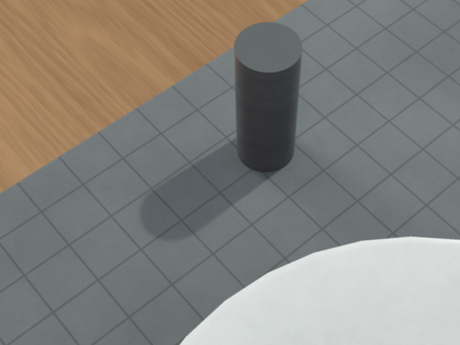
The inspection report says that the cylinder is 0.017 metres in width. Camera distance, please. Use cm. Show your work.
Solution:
Physical size ~ 1.7 cm (from the question)
Endpoints: (235, 97), (298, 97)
Size in pixels = 298 - 235 = 63 px
Focal length ~ 790 px
Depth = focal length * physical size / size in pixels = 790 * 1.7 / 63 = 21.3 cm
